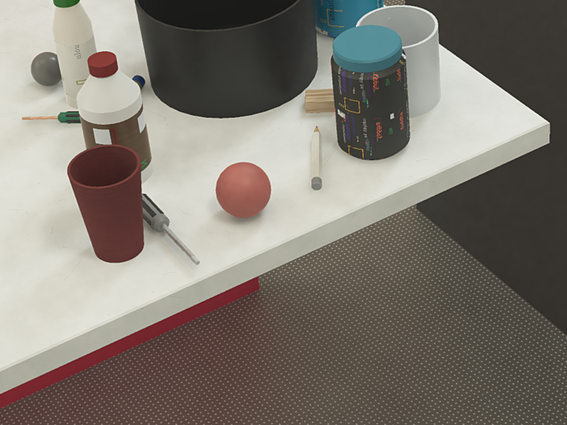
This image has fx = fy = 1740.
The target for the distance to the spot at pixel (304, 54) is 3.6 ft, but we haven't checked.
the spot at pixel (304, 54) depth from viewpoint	6.3 ft
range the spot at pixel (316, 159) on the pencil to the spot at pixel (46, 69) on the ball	1.2 ft
